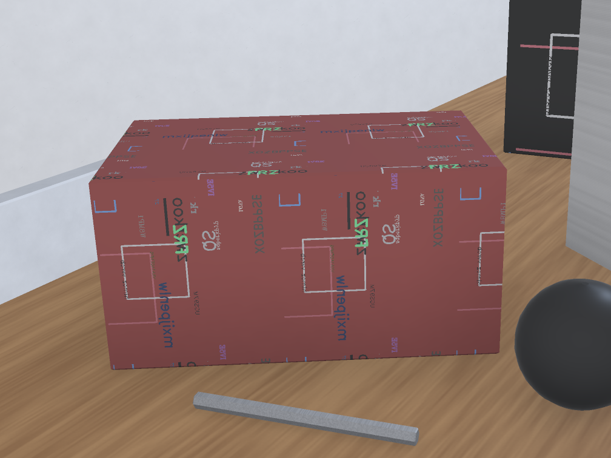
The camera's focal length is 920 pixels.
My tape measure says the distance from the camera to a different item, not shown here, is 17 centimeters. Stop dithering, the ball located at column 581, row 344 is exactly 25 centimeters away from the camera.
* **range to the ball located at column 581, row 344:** 25 centimeters
